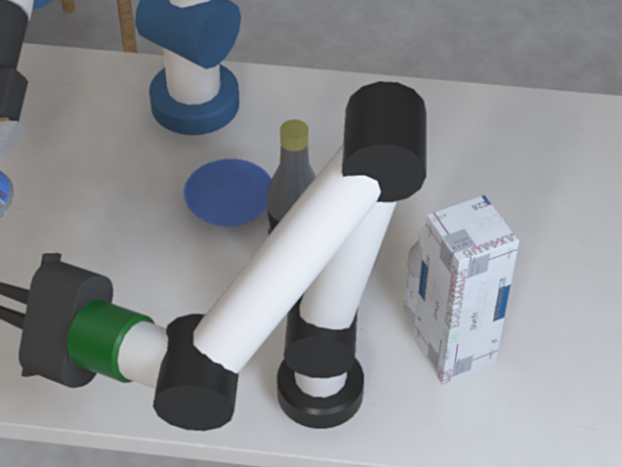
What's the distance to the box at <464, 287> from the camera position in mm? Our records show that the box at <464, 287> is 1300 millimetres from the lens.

1300 millimetres.

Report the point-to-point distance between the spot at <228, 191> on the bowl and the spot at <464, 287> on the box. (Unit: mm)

406 millimetres.

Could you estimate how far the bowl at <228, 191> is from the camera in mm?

1600 millimetres.

